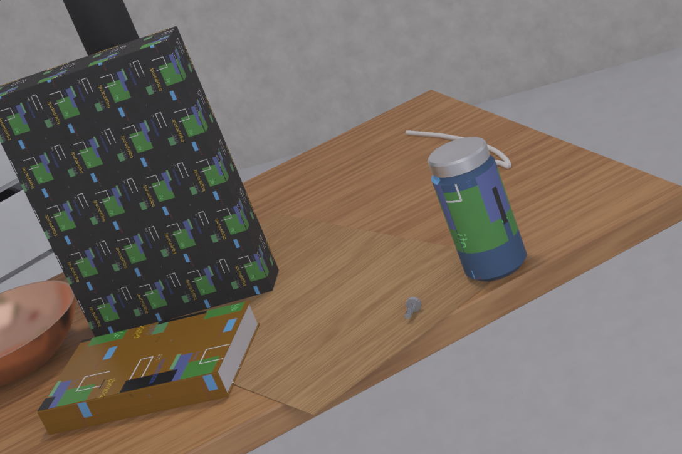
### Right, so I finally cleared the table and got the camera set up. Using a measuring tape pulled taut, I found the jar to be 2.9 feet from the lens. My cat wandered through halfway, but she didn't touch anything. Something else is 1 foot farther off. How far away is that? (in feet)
That comes to 3.9 feet.

